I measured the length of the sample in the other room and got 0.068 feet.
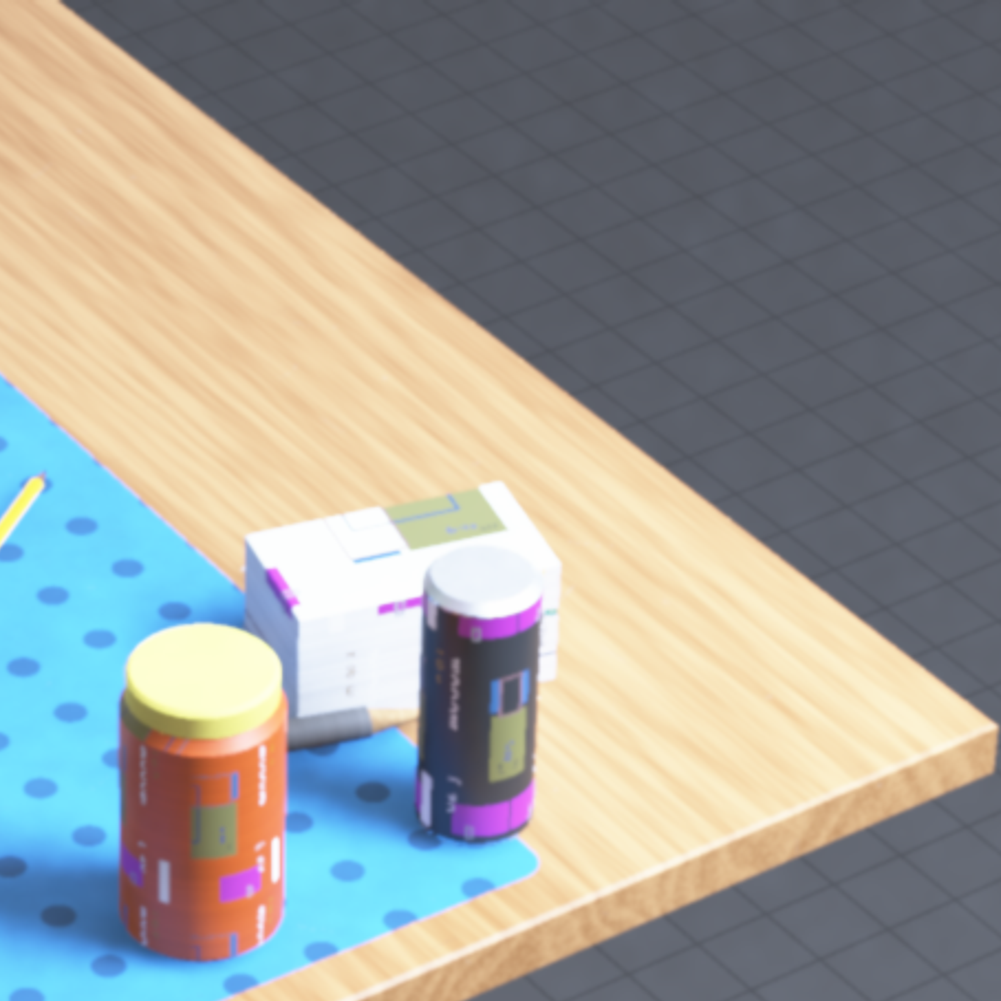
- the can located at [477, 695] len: 0.5 feet
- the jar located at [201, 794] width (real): 0.2 feet
